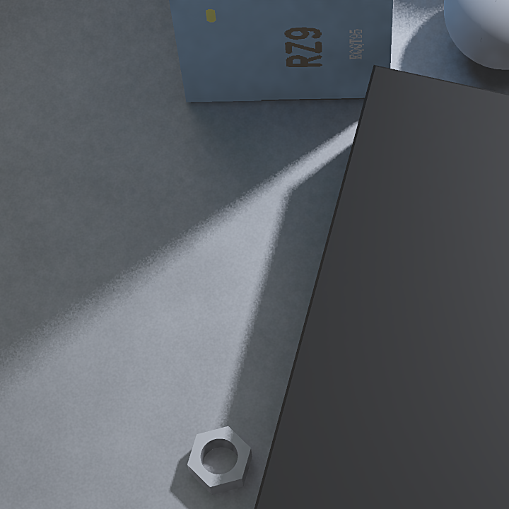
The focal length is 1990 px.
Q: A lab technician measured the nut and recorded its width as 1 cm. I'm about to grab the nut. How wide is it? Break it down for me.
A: Physical span = 1.0 cm, as given
No estimate is needed, so the answer is 1.0 cm.
